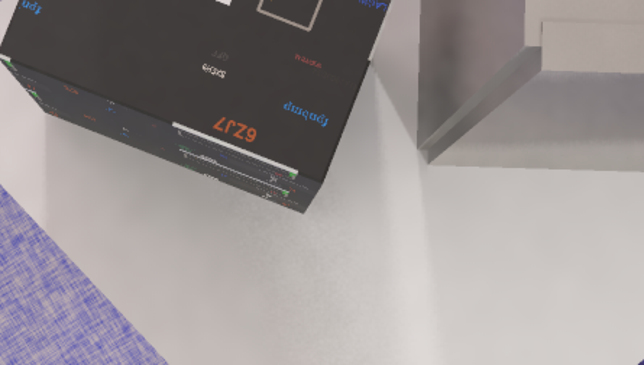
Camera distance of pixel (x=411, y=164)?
72 cm or so.
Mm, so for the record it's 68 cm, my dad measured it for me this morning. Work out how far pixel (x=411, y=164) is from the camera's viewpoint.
The depth is 68 cm.
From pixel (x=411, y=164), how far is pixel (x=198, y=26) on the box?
I get 16 cm.
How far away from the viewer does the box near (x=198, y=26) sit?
54 cm from the camera.
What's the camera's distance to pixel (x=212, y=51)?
It's 54 cm away.
